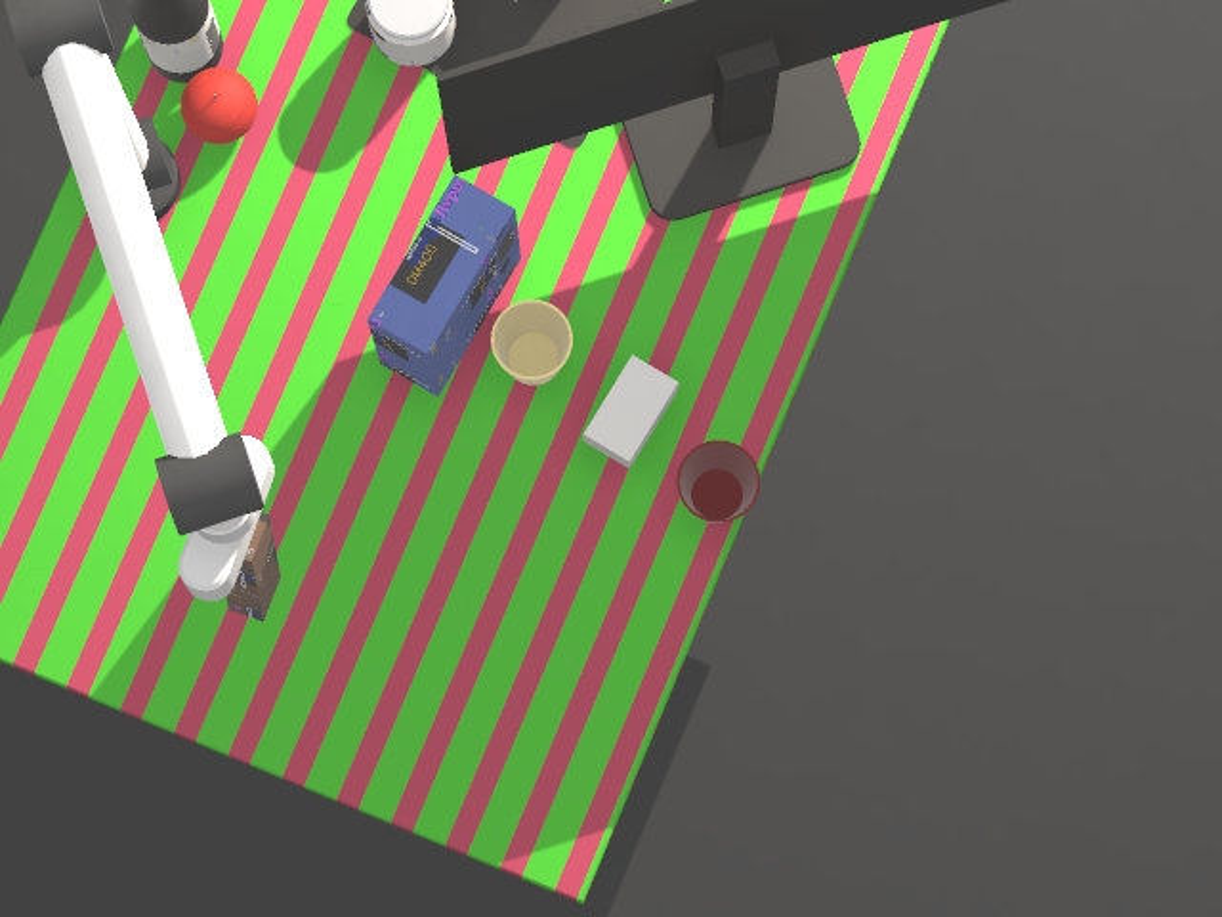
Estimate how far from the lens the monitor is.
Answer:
approx. 14.1 ft
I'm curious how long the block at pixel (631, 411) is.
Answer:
approx. 0.3 ft
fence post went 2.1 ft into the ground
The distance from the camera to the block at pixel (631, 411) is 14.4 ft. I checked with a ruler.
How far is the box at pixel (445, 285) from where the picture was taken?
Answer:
approx. 13.9 ft
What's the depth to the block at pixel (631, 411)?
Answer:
14.4 ft
